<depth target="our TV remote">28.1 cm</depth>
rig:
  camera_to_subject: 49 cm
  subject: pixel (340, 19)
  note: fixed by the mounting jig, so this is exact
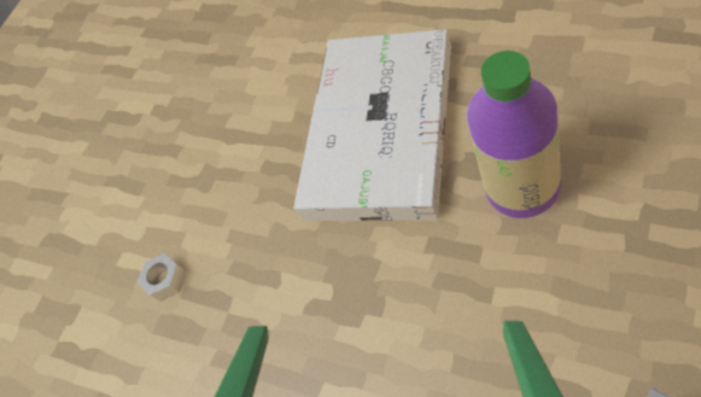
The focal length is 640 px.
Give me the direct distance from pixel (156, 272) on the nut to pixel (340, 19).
22.9 cm
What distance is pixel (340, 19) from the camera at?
49 cm
